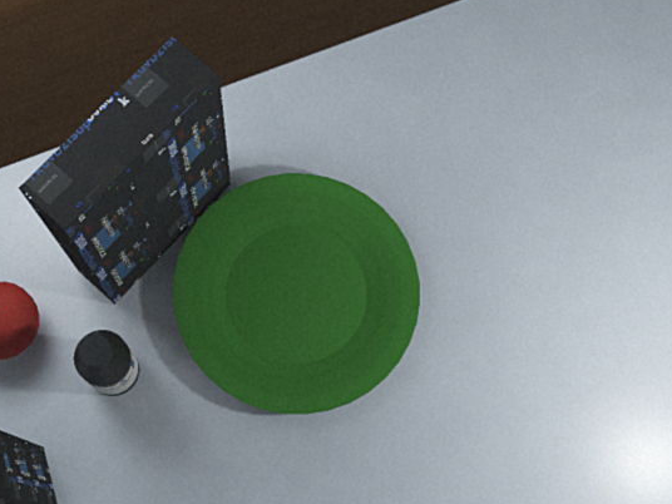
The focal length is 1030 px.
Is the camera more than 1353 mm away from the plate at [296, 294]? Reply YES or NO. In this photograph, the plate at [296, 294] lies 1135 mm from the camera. NO.
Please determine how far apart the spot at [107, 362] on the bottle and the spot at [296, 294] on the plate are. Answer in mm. The Euclidean distance from the spot at [107, 362] on the bottle to the spot at [296, 294] on the plate measures 239 mm.
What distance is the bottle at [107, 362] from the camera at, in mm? The bottle at [107, 362] is at a depth of 989 mm.
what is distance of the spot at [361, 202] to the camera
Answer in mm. The depth of the spot at [361, 202] is 1152 mm.
